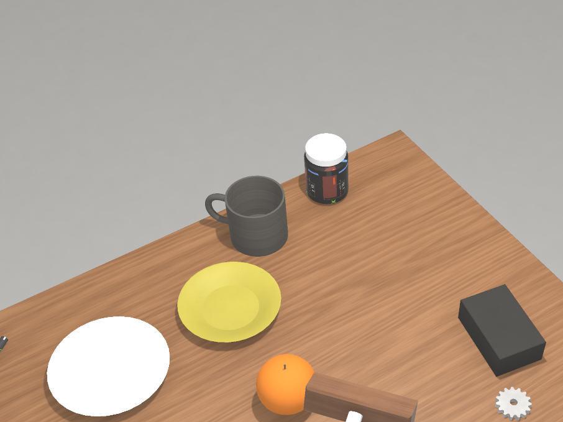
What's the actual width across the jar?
Maybe 64 millimetres.
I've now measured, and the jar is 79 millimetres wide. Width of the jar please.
79 millimetres
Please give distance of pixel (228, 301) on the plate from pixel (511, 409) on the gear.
I get 514 millimetres.
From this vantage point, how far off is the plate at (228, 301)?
That's 1568 millimetres.
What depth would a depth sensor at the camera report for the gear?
That's 1427 millimetres.
